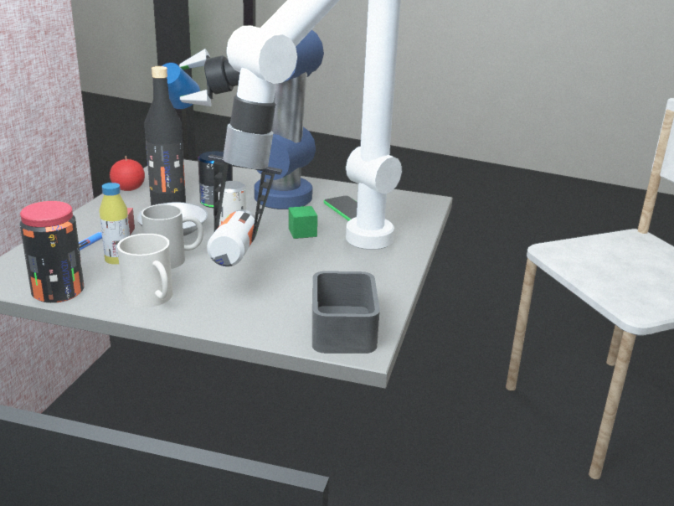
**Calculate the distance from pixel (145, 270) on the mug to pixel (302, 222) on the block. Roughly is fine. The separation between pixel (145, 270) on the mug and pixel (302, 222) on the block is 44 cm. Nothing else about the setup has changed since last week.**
44 cm.

